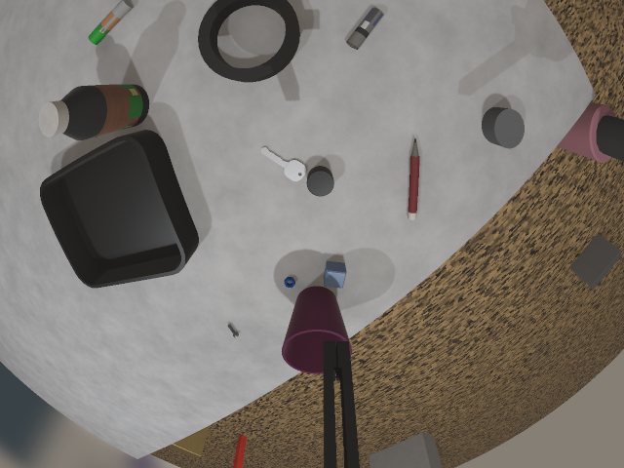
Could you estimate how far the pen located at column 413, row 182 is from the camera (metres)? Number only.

0.306

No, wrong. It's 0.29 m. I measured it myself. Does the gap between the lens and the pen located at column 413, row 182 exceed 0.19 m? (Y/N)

Y.

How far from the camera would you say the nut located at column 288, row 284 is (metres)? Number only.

0.357

